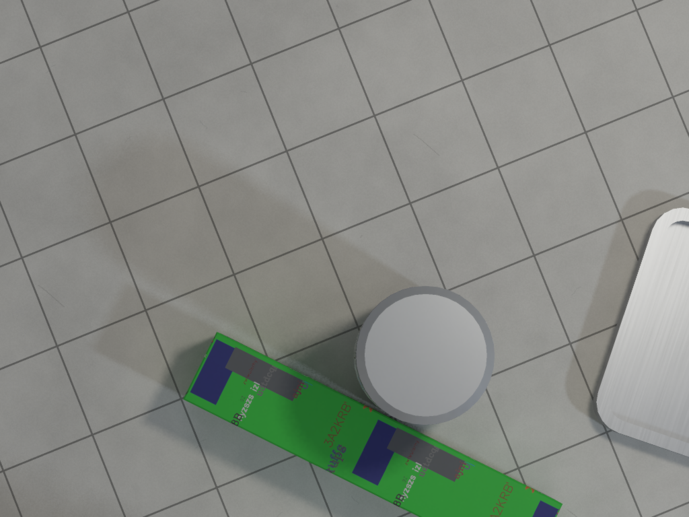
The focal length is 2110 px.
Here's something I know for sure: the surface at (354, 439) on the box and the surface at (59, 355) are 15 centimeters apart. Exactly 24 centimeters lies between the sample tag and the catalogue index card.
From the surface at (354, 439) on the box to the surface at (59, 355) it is 15 centimeters.
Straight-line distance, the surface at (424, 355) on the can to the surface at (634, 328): 15 centimeters.
